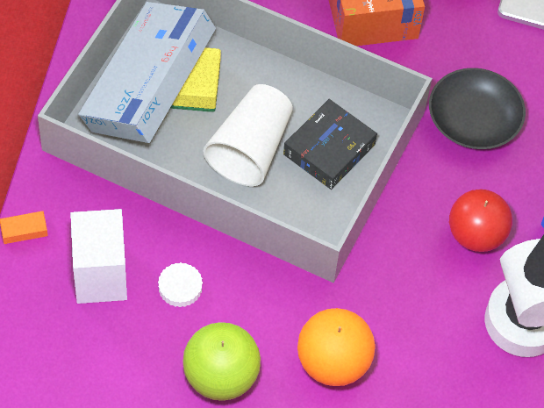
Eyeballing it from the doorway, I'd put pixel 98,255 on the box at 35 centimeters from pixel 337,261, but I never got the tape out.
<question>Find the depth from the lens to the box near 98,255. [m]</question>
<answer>1.82 m.</answer>
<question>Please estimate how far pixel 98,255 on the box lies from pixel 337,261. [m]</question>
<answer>0.26 m.</answer>
